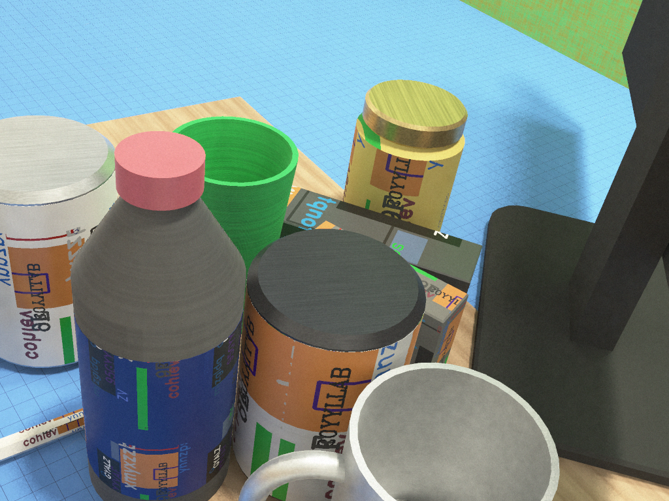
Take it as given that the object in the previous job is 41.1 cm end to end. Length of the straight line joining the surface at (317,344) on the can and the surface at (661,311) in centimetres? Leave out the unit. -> 29.4
